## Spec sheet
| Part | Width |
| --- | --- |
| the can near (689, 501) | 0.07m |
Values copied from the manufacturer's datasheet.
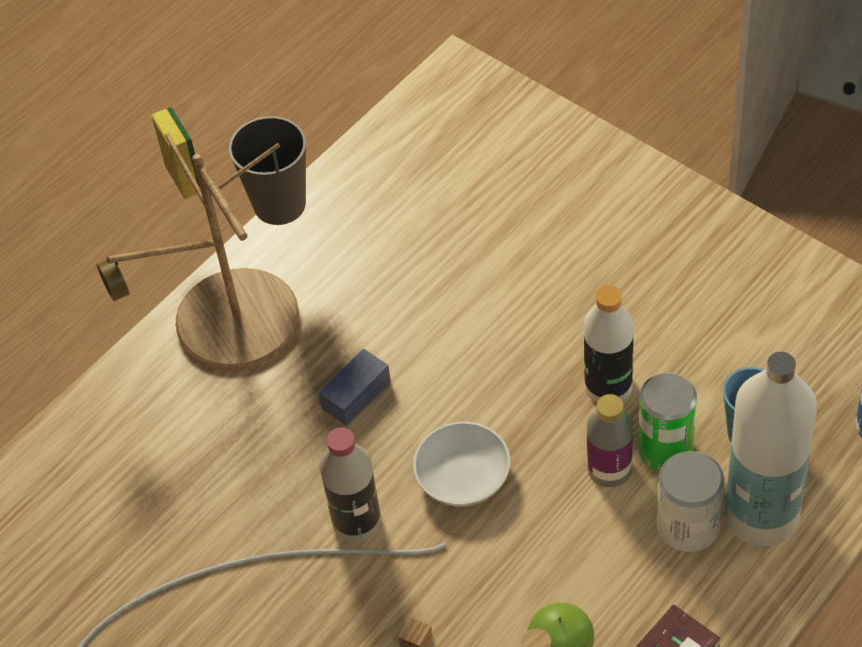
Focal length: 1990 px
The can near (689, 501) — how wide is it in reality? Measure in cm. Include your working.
True size = 7.0 cm (from the question)
No estimate is needed, so the answer is 7.0 cm.
